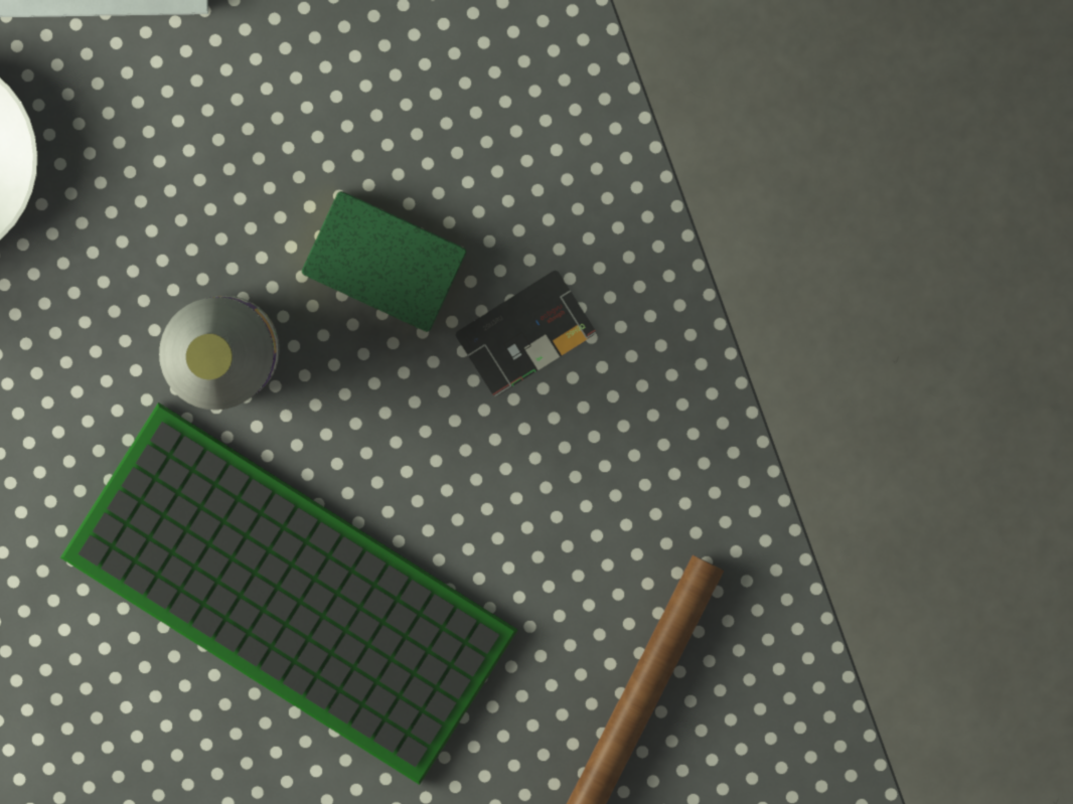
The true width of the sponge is 0.07 metres.
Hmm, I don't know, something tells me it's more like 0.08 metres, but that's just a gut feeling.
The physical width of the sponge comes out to 0.07 metres.
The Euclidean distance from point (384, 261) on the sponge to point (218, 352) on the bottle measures 0.3 metres.
